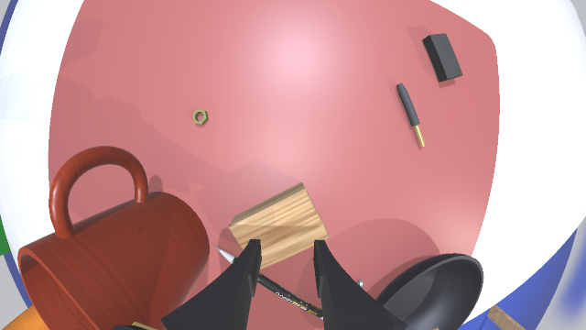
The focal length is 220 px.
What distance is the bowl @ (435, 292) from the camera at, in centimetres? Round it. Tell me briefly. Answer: The range from the camera to the bowl @ (435, 292) is 16 centimeters.
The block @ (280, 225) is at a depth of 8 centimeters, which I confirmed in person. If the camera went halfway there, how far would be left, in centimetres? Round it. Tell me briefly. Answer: That comes to 4 centimeters.
